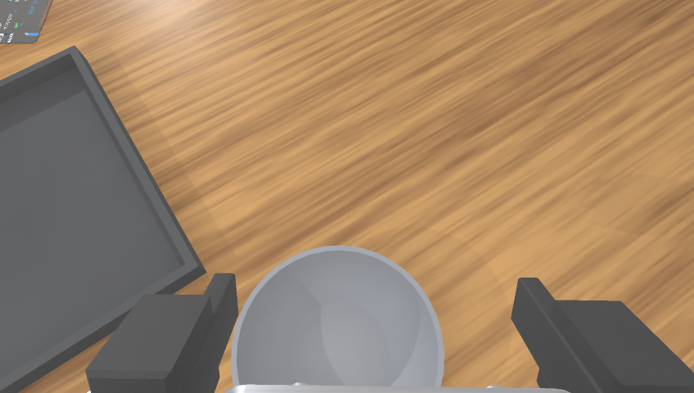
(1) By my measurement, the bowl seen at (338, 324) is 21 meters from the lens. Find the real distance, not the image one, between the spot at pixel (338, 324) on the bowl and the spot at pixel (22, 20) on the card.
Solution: 0.372 meters
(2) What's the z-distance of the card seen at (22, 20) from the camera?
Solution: 0.365 meters
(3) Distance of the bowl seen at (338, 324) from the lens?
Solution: That 21 meters doesn't fit this picture. I'd estimate 0.258 meters.
